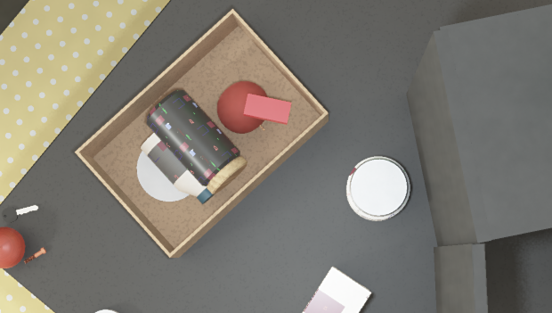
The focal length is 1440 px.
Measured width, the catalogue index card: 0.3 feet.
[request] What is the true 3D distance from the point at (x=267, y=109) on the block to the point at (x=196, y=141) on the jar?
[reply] About 0.4 feet.
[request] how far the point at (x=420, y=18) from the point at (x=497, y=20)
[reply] About 2 feet.
